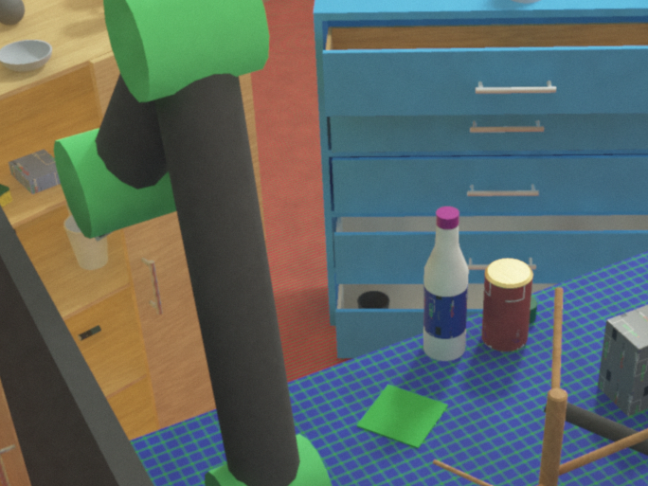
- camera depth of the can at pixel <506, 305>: 164 cm.
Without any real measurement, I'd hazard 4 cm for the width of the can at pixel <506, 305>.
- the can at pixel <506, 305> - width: 7 cm.
